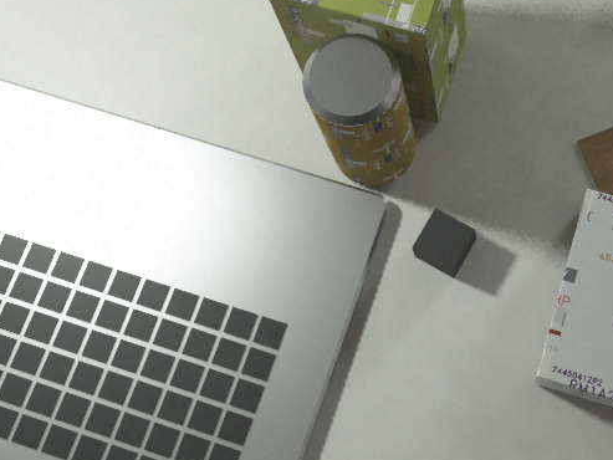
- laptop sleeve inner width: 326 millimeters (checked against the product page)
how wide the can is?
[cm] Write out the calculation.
Depth ≈ 62.0 cm
Edge pixels: (318, 124), (404, 95)
Span in pixels = √((404 - 318)² + (124 - 95)²) = 91 px
Focal length ≈ 1160 px
Real span = depth × span in pixels / focal length = 62.0 × 91 / 1160 = 4.9 cm
